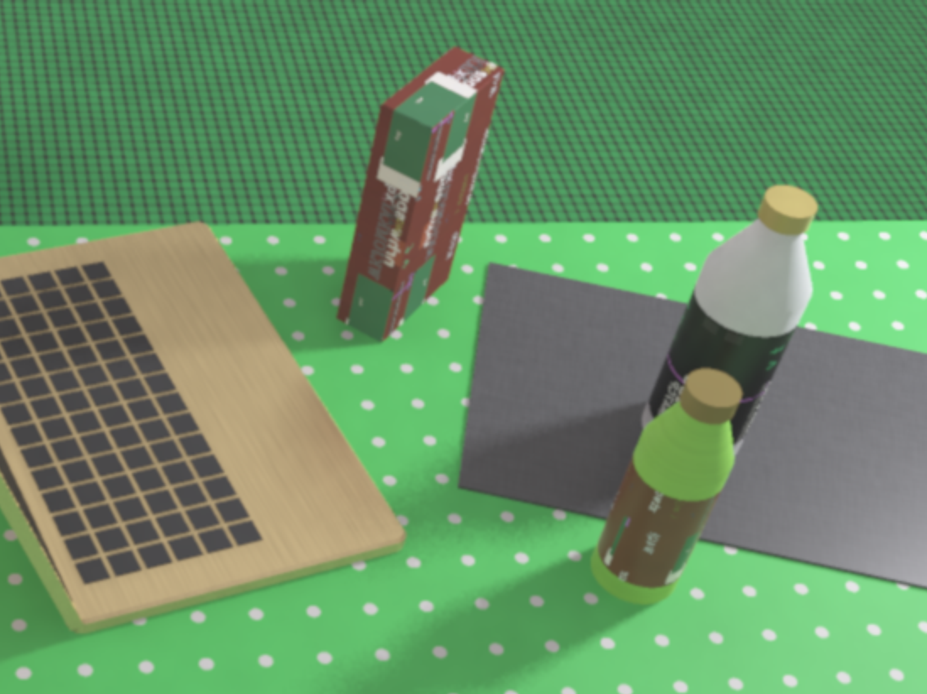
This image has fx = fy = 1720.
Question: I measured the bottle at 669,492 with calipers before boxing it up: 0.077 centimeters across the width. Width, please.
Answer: That 0.077 centimeters doesn't fit this picture. I'd estimate 5.1 centimeters.

